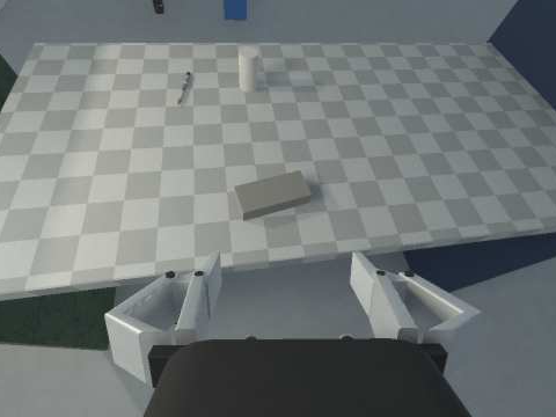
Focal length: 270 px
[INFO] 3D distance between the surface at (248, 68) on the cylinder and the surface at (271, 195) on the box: 10.2 inches
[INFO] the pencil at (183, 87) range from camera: 19.8 inches
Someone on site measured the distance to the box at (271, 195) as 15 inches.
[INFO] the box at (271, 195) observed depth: 15 inches
